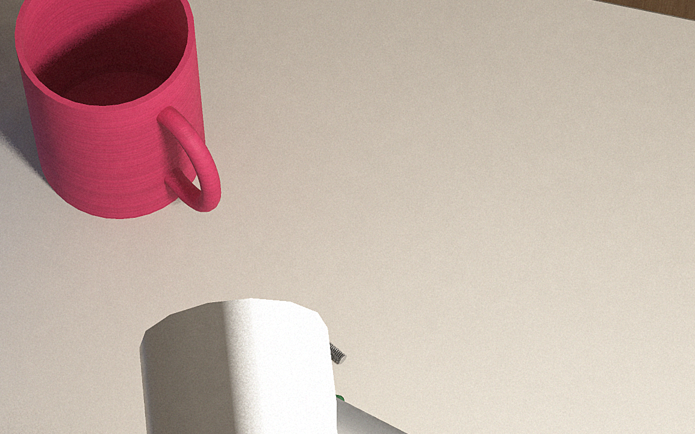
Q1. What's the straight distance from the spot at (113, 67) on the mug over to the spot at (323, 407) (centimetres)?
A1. 49.8 centimetres

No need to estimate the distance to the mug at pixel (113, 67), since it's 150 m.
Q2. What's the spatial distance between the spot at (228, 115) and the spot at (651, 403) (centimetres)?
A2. 26.1 centimetres

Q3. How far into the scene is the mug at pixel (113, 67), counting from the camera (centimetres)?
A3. Roughly 148.1 centimetres. The 150 m figure must have the wrong number or unit.

